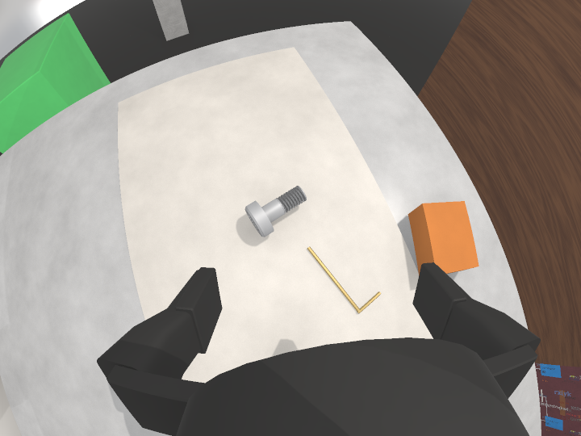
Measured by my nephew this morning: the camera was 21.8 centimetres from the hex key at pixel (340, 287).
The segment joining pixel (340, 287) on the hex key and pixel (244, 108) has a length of 21.3 centimetres.
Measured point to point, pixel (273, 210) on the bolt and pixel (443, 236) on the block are 15.1 centimetres apart.
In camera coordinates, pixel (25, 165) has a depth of 25 centimetres.
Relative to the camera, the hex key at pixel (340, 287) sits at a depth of 21.8 centimetres.
